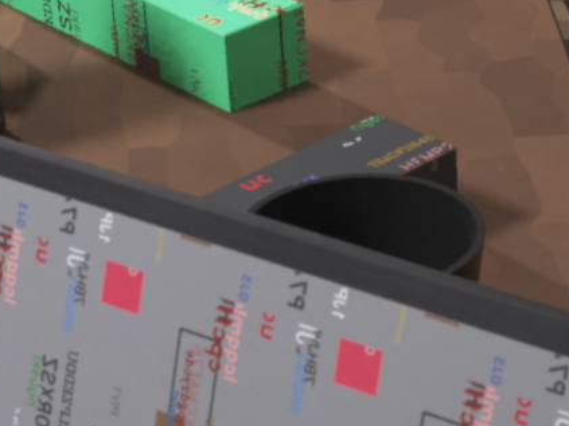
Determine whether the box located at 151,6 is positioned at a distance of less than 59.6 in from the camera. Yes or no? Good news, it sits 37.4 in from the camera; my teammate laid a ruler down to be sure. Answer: Yes.
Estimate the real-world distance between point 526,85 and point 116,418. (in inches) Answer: It comes to 16 in.
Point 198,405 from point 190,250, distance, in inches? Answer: Straight line: 1.3 in.
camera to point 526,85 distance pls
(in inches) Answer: The depth is 37 in.
